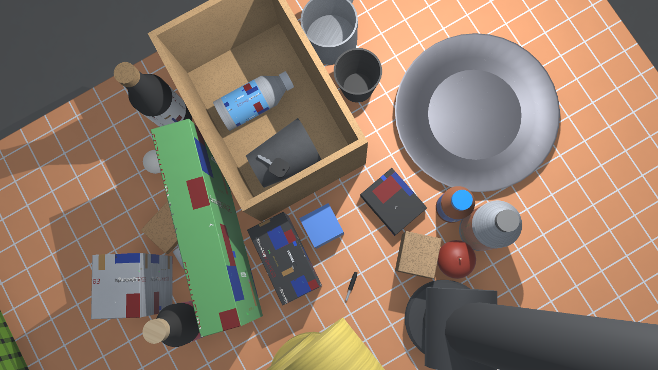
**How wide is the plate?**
I'd say 26.8 cm.

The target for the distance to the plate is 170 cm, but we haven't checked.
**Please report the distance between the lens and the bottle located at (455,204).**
Somewhere near 89.1 cm.

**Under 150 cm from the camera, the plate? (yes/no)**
yes

